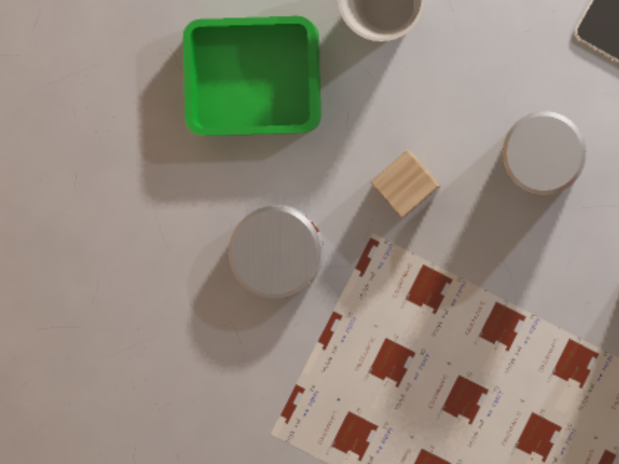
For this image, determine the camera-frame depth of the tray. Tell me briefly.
I'd say 1.87 m.
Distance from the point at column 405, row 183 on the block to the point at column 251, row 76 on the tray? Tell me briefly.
Somewhere around 0.18 m.
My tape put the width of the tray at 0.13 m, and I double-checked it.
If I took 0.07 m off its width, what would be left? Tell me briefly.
Going by the figure you gave, it's 0.06 m.
